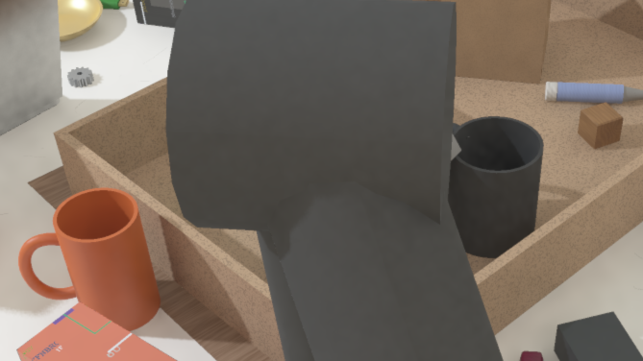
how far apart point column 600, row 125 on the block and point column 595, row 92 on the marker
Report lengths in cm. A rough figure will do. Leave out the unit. 8
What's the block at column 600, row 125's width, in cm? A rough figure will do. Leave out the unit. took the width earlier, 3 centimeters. 3
